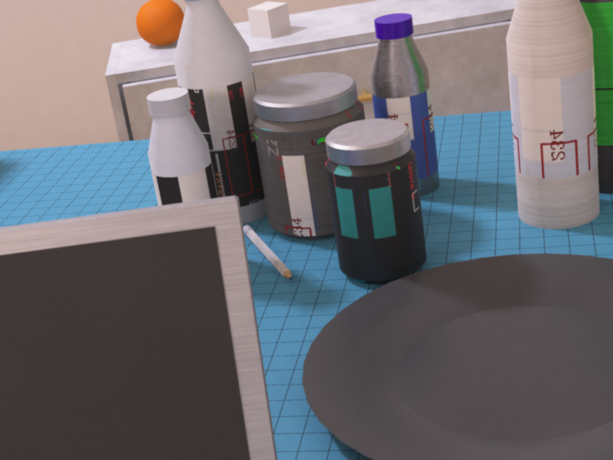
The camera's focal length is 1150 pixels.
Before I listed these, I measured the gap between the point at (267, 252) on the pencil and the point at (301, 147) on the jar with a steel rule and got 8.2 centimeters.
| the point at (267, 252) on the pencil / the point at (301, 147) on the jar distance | 8.2 centimeters |
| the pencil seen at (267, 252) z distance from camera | 86.3 centimeters |
